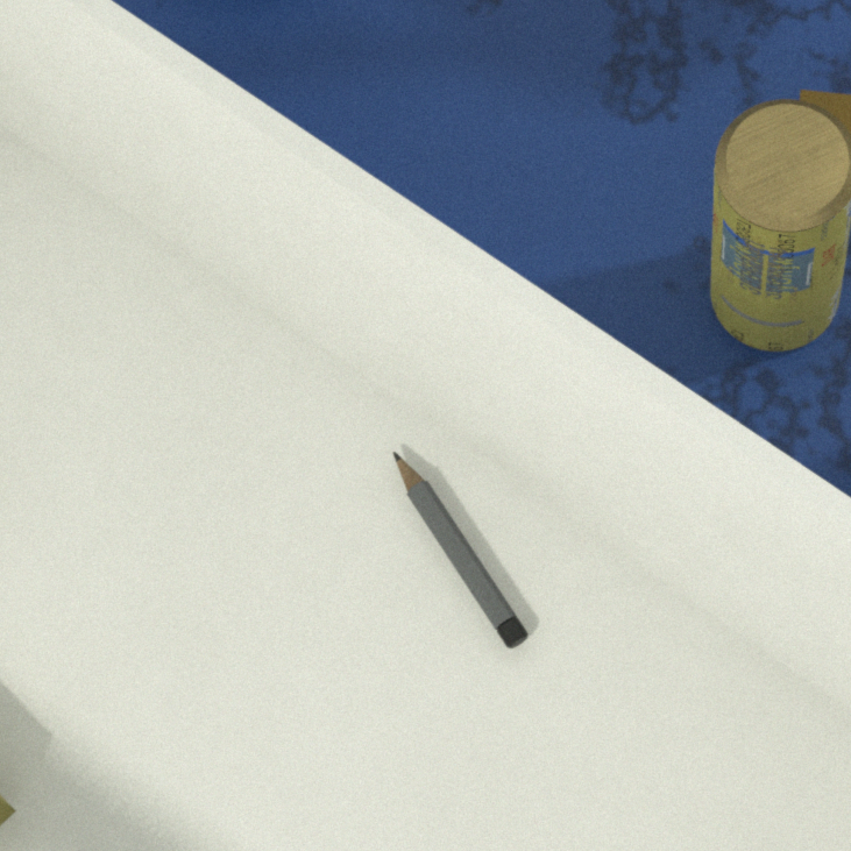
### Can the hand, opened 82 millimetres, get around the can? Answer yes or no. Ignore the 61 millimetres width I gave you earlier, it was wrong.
yes

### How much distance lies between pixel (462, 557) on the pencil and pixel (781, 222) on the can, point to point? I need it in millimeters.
194

